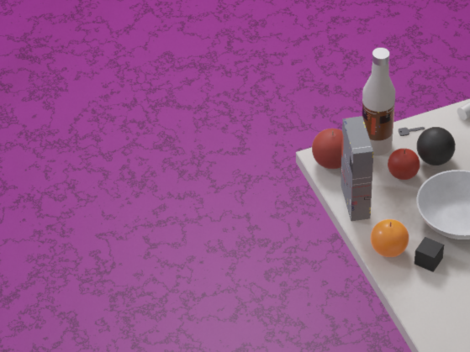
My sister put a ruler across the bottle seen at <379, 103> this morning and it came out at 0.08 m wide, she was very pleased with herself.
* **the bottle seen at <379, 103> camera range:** 3.6 m
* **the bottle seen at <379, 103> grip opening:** 0.08 m
